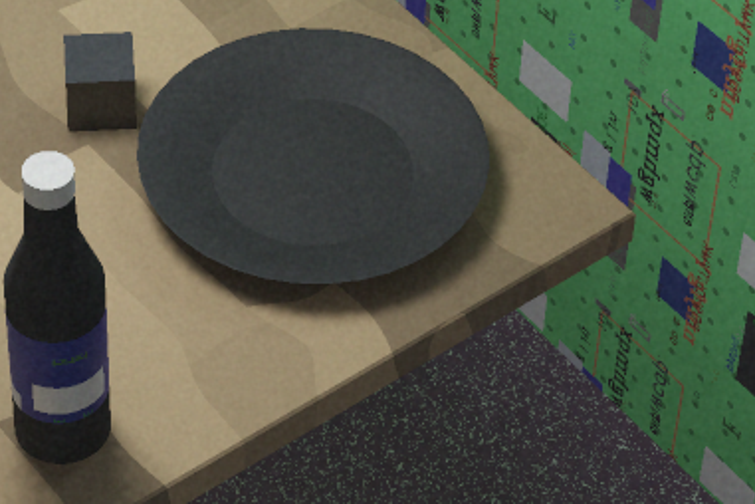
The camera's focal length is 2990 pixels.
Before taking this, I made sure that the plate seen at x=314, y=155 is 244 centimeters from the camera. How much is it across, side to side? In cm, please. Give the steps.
Depth: about 244.0 cm, as given
Edge pixels: (137, 155), (488, 155)
Size in the image = 488 - 137 = 351 px
Real size = depth * size in the image / focal length = 244.0 * 351 / 2990 = 28.6 cm
